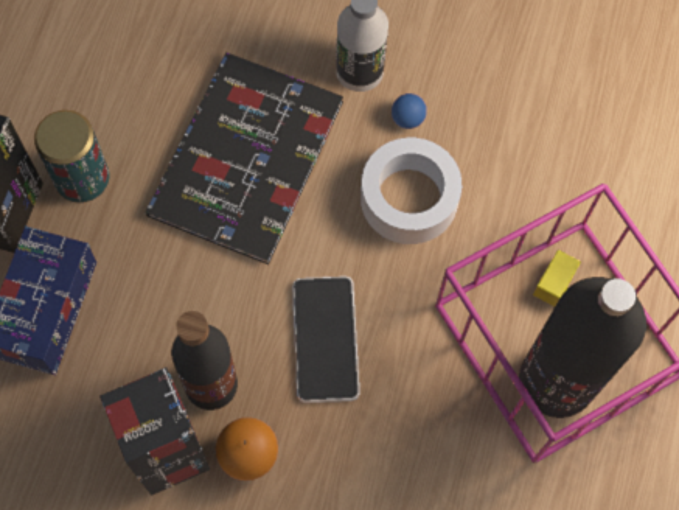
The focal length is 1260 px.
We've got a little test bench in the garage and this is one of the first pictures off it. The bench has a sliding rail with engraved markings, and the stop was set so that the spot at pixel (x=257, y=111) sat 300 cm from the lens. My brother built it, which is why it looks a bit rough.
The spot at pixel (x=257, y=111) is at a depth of 300 cm.
